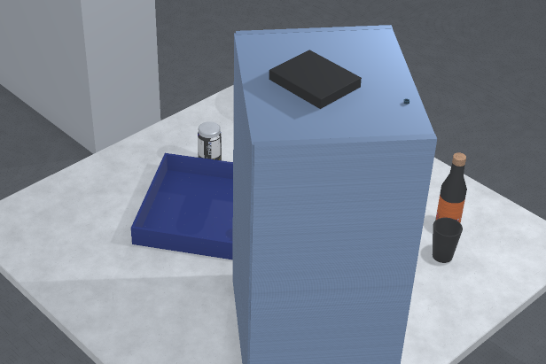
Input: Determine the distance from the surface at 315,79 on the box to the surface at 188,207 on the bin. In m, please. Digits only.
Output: 0.85
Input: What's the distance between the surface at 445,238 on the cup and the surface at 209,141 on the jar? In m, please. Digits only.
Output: 0.65
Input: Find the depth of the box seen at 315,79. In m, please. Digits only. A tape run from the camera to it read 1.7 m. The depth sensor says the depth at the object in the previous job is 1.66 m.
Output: 1.7
